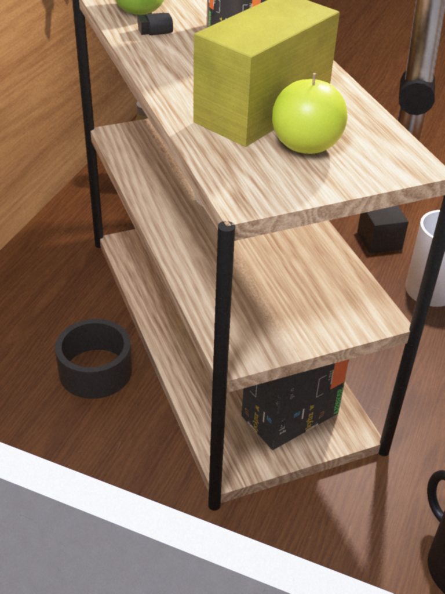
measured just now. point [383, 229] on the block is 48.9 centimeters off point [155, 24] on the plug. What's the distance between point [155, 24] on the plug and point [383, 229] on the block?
Based on your figure, 48.9 centimeters.
